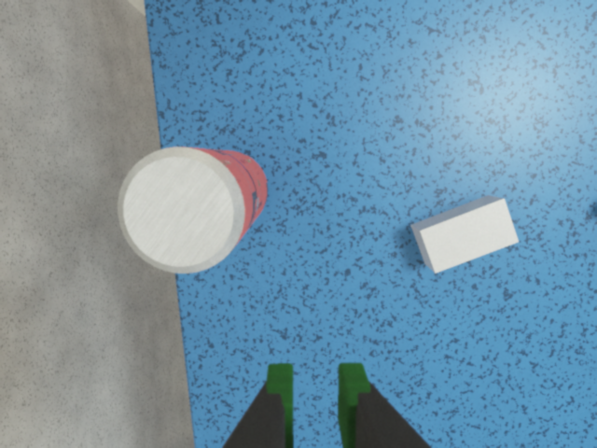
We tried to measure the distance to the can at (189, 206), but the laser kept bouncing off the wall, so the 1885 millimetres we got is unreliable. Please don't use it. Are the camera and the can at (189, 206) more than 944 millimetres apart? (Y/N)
N.
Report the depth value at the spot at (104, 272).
Approx. 556 millimetres.
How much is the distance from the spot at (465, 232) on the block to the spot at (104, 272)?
Approx. 435 millimetres.
